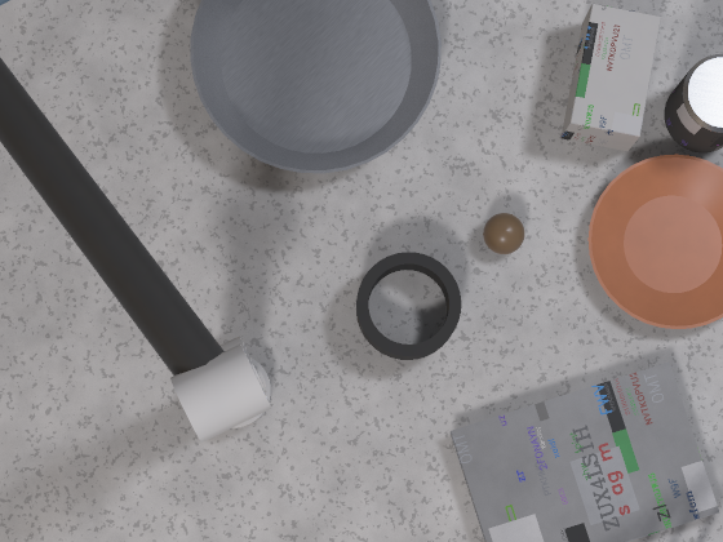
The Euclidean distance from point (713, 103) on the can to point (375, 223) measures 0.34 metres.
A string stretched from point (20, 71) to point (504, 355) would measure 0.55 metres.
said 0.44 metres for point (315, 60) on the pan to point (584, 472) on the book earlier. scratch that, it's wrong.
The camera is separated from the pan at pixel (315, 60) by 1.87 metres.
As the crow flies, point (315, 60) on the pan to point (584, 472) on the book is 0.47 metres.
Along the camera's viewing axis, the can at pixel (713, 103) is 1.76 metres out.
